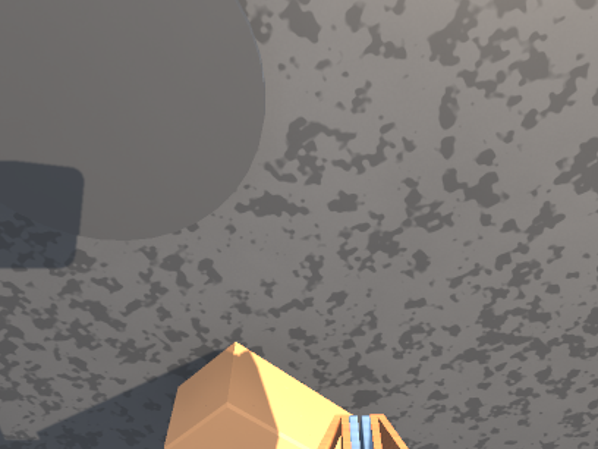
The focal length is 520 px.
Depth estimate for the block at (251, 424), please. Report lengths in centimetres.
18 cm
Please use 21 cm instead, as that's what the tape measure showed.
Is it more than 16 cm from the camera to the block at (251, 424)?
Yes
